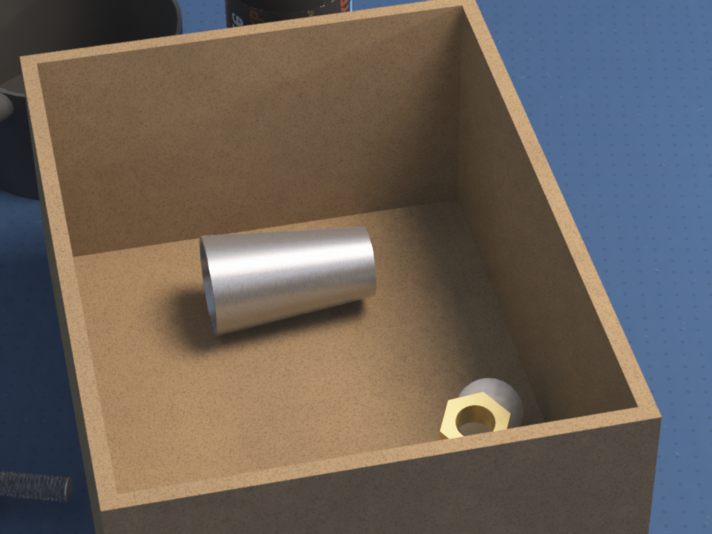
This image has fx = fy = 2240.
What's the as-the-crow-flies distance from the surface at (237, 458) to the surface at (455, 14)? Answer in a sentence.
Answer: Measured point to point, the surface at (237, 458) and the surface at (455, 14) are 32.8cm apart.
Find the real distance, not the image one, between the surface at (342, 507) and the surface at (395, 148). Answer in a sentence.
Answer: The vector from the surface at (342, 507) to the surface at (395, 148) has a length of 41.7cm.
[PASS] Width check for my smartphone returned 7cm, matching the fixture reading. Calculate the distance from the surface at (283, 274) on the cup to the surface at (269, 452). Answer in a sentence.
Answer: The Euclidean distance from the surface at (283, 274) on the cup to the surface at (269, 452) measures 12cm.
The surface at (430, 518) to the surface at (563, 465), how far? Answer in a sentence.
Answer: As the crow flies, the surface at (430, 518) to the surface at (563, 465) is 7.7cm.
